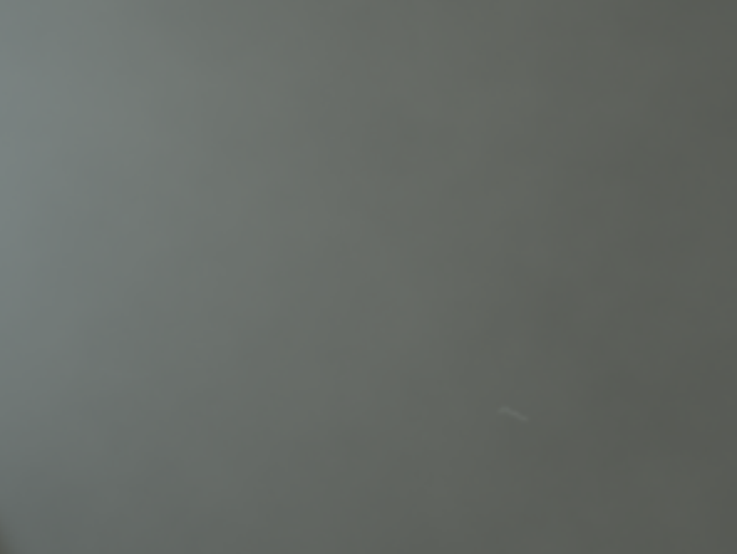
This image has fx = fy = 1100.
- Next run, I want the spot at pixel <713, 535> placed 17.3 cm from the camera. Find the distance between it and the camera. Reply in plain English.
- Depth: 23.7 cm.
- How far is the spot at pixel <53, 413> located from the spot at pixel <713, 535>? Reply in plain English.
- Straight line: 14.1 cm.
